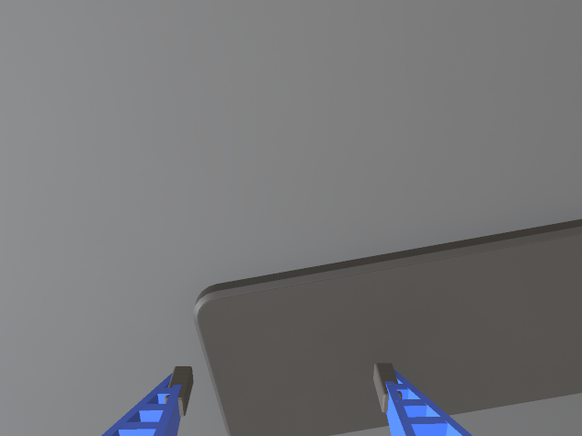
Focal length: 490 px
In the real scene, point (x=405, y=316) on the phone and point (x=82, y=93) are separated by 12.2 centimeters, point to point.
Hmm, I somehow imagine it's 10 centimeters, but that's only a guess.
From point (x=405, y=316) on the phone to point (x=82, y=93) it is 12.2 centimeters.
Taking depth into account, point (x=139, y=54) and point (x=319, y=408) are 13.2 centimeters apart.
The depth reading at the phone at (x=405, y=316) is 16.3 centimeters.
